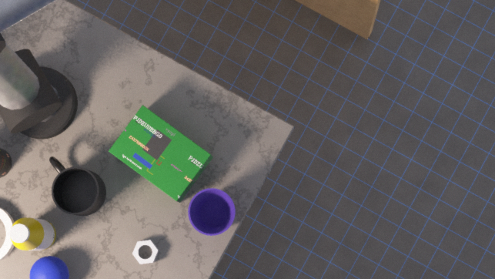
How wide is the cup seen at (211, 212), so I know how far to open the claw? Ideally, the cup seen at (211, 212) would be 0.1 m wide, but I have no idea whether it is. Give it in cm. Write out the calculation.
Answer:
Distance ~ 220.8 cm
Edges: (195, 228), (228, 195)
Apparent span = sqrt((228 - 195)**2 + (228 - 195)**2) = 47 px
Focal length ~ 1310 px
Actual span = distance * apparent span / focal length = 220.8 * 47 / 1310 = 7.9 cm
